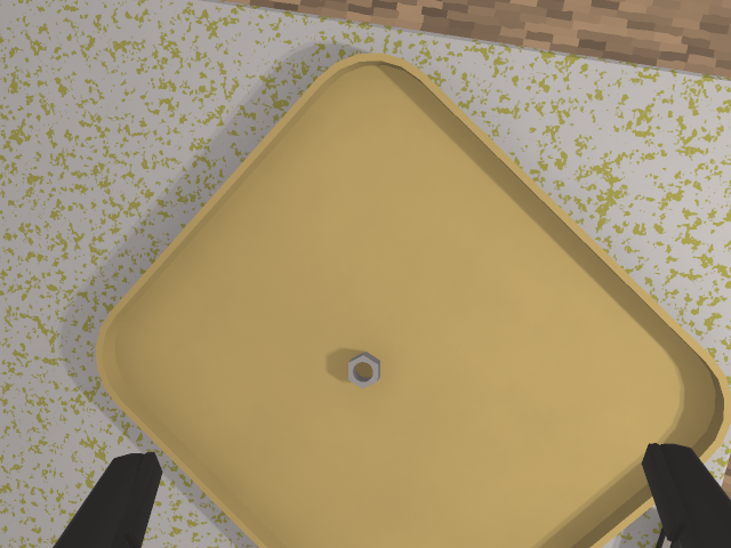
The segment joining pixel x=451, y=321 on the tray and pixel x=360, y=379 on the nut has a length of 0.058 m.
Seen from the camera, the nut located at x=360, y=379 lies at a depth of 0.37 m.
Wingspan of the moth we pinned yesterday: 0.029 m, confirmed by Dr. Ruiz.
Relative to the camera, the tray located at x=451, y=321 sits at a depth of 0.362 m.
